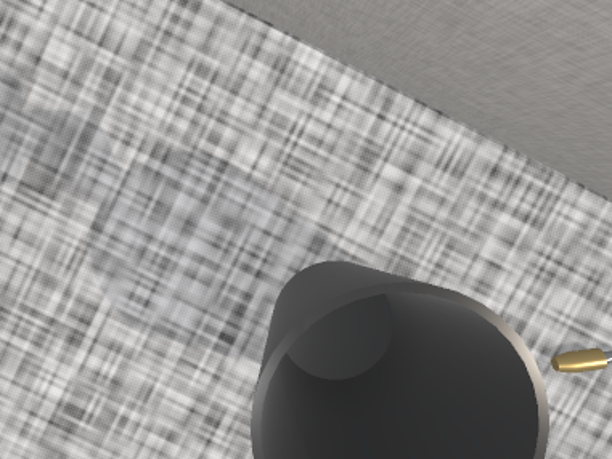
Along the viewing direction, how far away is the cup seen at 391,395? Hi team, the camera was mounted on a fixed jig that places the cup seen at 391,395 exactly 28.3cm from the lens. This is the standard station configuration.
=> 28.3cm
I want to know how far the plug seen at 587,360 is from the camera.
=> 31.9cm
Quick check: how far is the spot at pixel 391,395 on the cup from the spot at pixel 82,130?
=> 20.7cm
